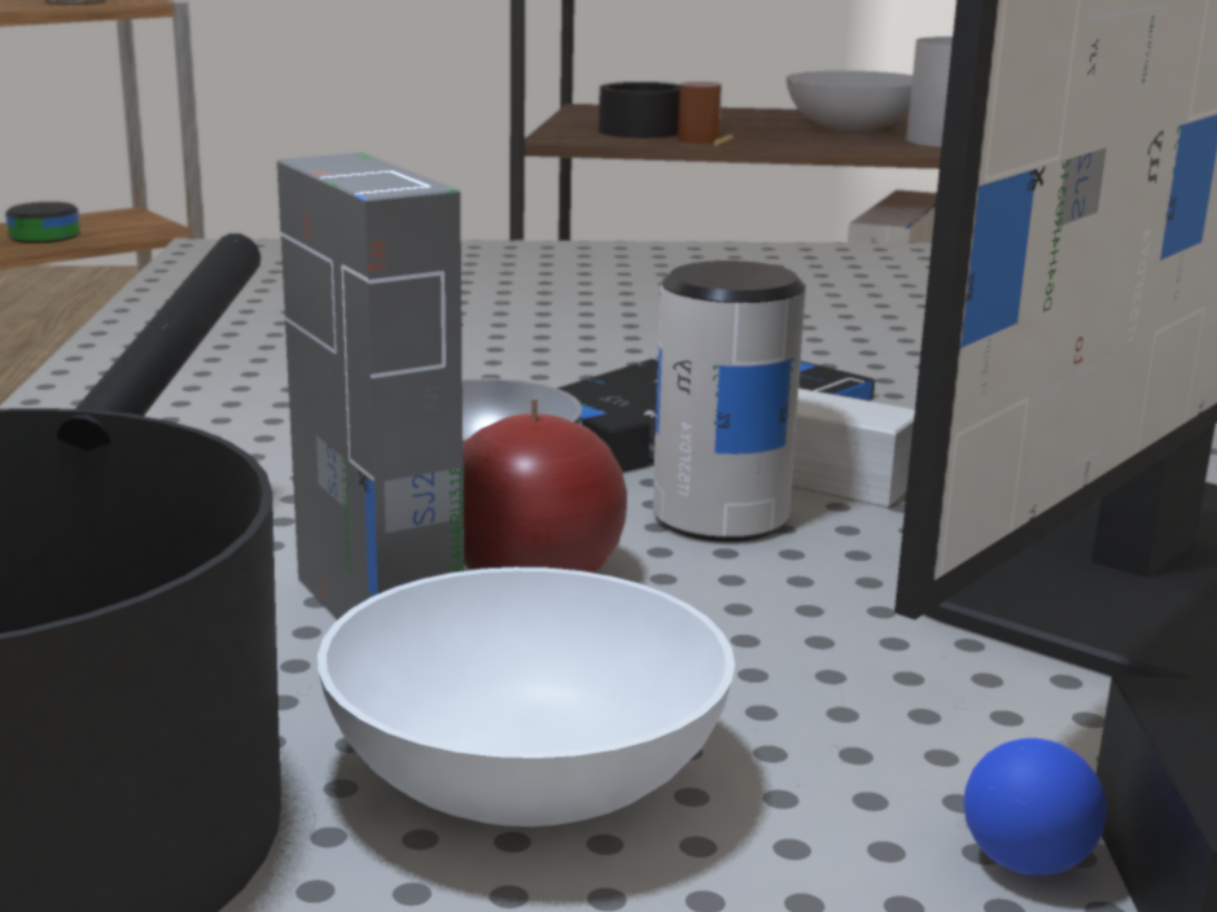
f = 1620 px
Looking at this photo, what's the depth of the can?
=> About 736 millimeters.
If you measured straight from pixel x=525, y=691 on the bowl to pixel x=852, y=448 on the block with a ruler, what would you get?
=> About 276 millimeters.
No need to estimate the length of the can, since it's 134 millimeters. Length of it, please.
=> 134 millimeters.
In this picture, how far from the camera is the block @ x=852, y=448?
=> About 823 millimeters.
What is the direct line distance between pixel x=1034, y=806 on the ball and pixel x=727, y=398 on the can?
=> About 293 millimeters.
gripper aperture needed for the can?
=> About 65 millimeters.
